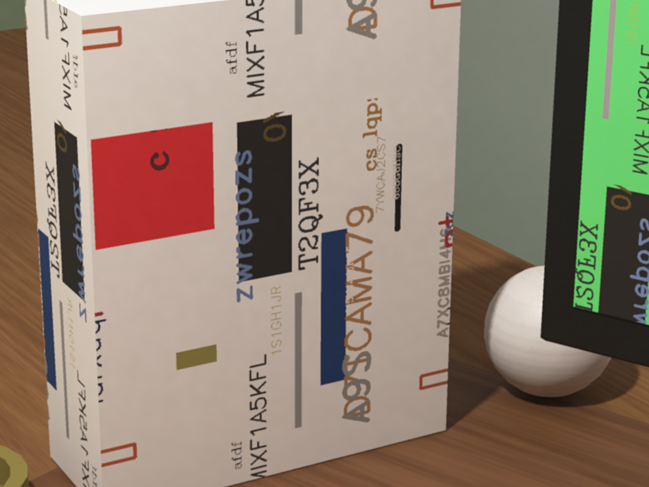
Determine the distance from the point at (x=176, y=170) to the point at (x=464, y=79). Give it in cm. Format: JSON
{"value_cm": 73.2}
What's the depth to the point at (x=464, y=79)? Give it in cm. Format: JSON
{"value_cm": 130.6}
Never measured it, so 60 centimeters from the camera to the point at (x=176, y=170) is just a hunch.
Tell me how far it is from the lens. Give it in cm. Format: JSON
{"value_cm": 59.9}
